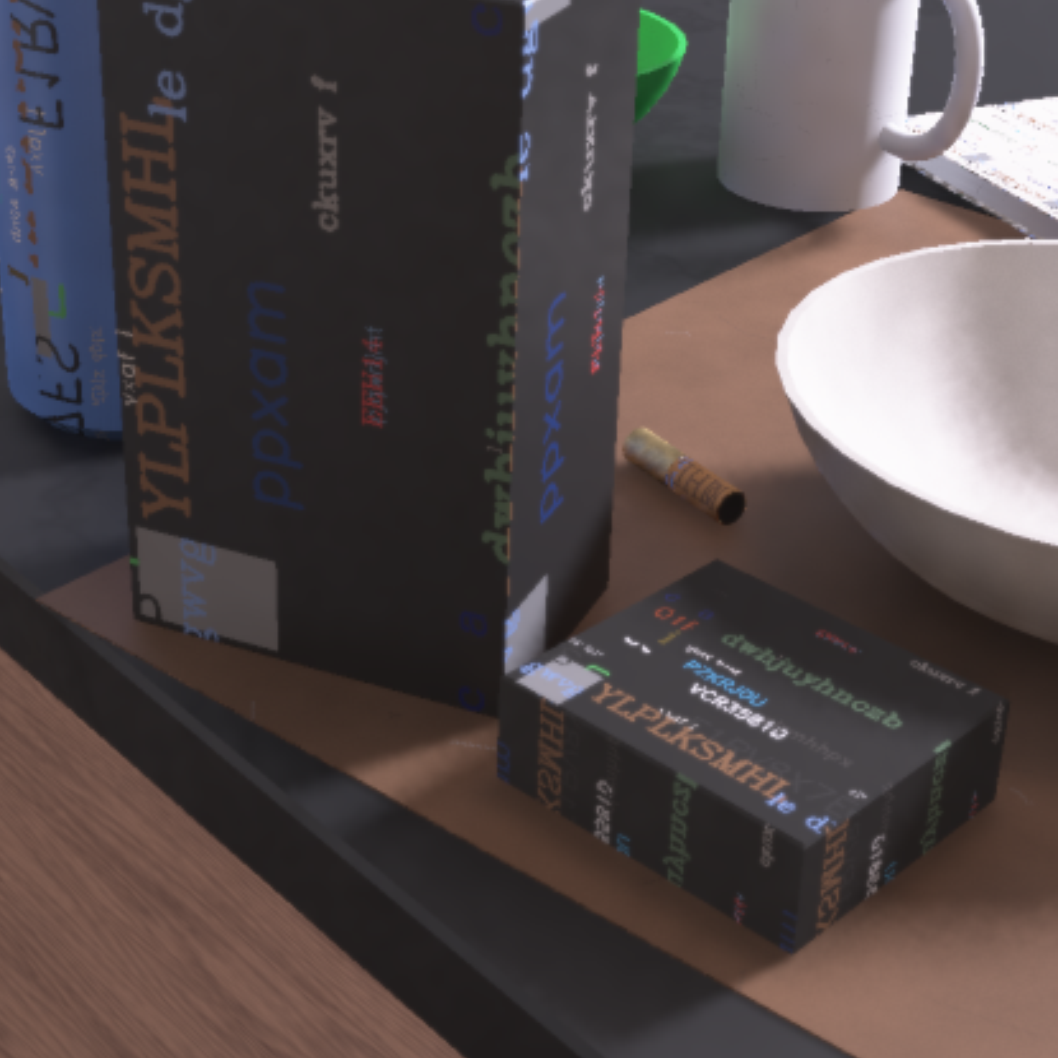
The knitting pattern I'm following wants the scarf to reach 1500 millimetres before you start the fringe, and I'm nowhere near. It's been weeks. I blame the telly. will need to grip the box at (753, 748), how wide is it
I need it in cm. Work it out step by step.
Distance from the camera ≈ 47.4 cm
Endpoints: (582, 635), (931, 846)
Span in pixels = sqrt((931 - 582)^2 + (846 - 635)^2) = 408 px
Focal length ≈ 2180 px
Real span = distance from the camera * span in pixels / focal length = 47.4 * 408 / 2180 = 8.9 cm
